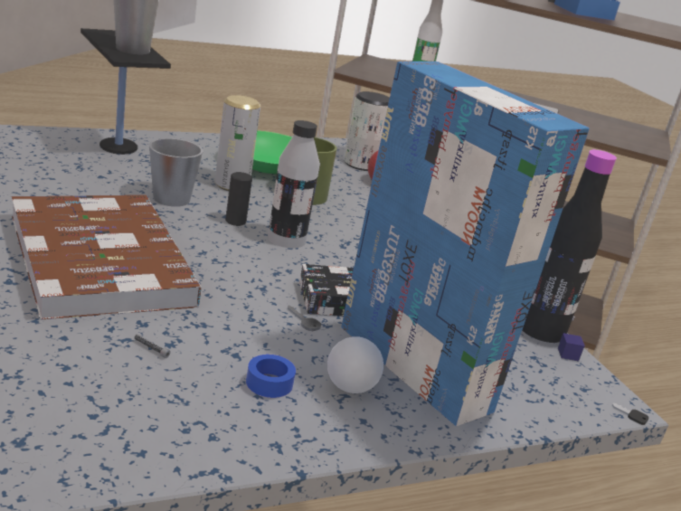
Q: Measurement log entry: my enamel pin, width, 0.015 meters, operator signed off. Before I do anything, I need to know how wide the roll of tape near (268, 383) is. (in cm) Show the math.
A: Depth ≈ 79.6 cm
Endpoints: (247, 372), (293, 379)
Span in pixels = √((293 - 247)² + (379 - 372)²) = 47 px
Focal length ≈ 820 px
Actual span = depth · span in pixels / focal length = 79.6 · 47 / 820 = 4.6 cm
